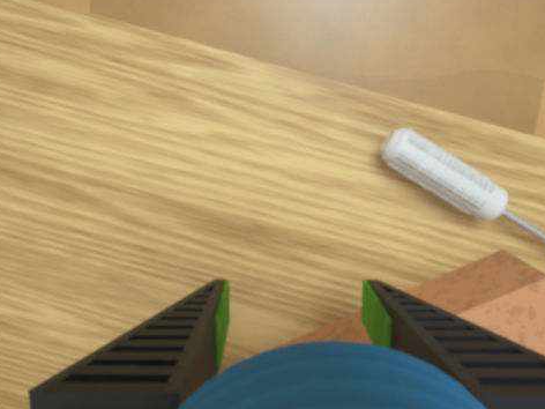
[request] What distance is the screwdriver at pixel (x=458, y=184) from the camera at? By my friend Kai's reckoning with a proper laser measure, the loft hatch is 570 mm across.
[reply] Around 166 mm
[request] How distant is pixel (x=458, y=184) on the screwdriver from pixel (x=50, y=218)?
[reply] Around 180 mm
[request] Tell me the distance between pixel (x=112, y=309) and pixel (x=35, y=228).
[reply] Around 52 mm
